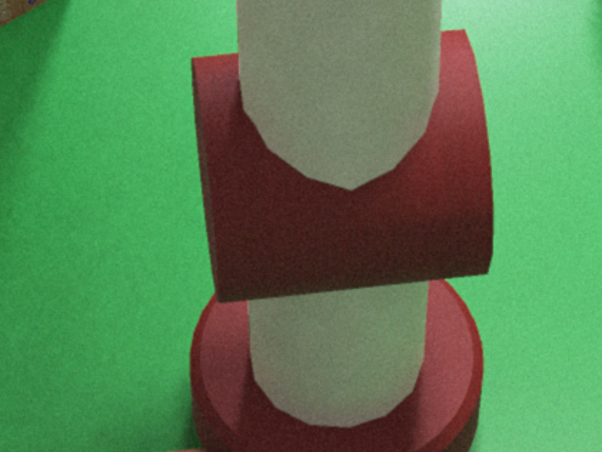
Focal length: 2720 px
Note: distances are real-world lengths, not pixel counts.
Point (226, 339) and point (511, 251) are 12.8 cm apart.
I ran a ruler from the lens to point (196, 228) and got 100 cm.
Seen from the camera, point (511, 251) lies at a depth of 99.3 cm.
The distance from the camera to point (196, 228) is 100 cm.
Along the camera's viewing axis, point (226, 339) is 93.2 cm out.
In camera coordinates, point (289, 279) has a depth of 82 cm.
